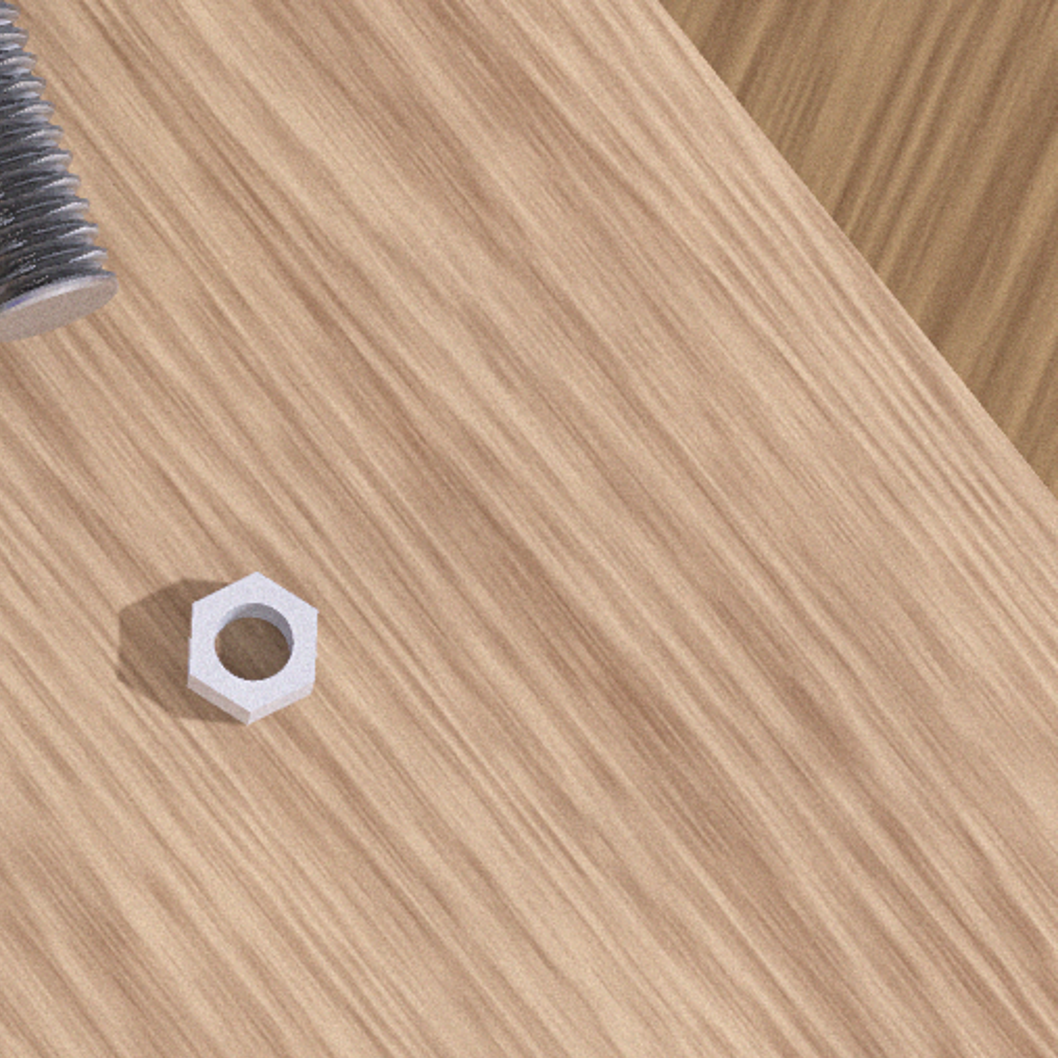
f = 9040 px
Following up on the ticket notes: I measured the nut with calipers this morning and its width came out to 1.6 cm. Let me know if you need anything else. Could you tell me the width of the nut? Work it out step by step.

Actual span = 1.6 cm (as stated)
So the width is 1.6 cm.
